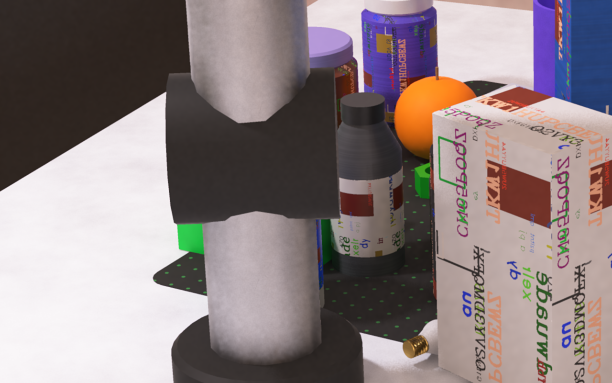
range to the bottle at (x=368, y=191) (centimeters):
140
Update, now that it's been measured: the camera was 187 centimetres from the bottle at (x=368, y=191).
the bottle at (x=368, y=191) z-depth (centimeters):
187
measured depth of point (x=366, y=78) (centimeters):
226
